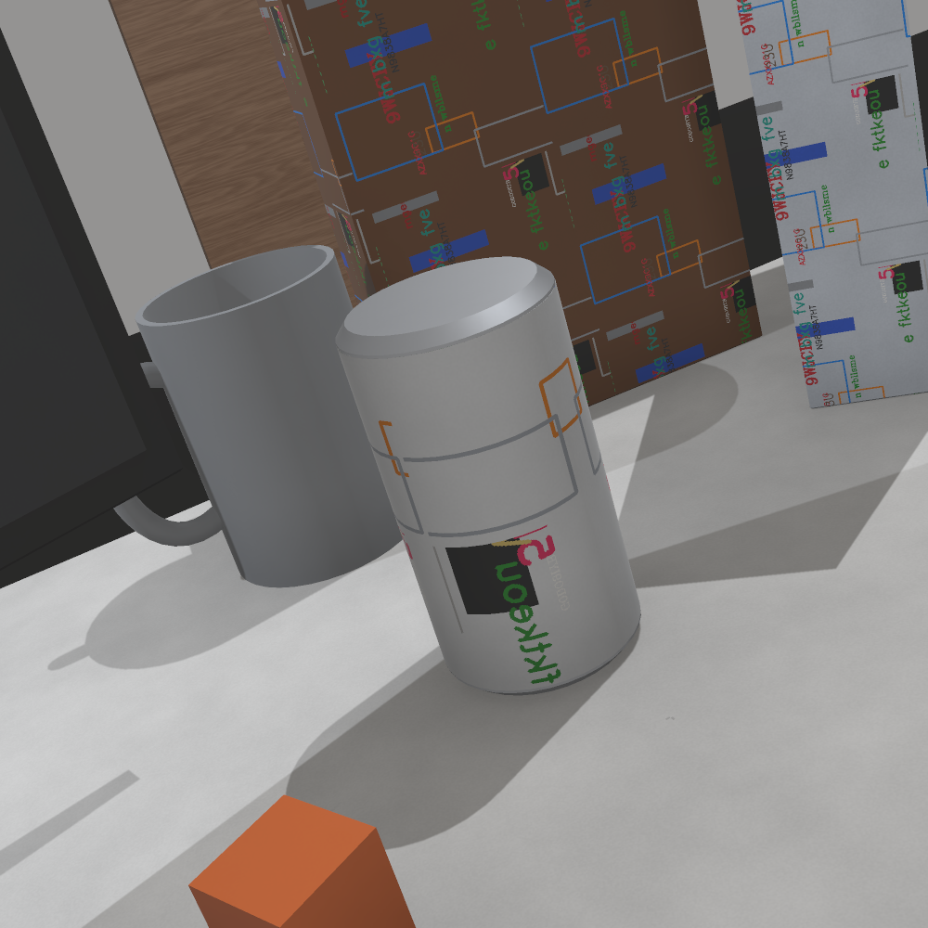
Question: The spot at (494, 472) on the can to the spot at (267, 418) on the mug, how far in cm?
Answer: The segment joining the spot at (494, 472) on the can and the spot at (267, 418) on the mug has a length of 14.1 cm.

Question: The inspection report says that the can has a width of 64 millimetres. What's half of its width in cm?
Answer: It works out to 3.2 cm.

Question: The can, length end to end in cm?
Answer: The span of the can along its longest direction is 13.3 cm.

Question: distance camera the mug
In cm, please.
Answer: In camera coordinates, the mug has a depth of 46.4 cm.

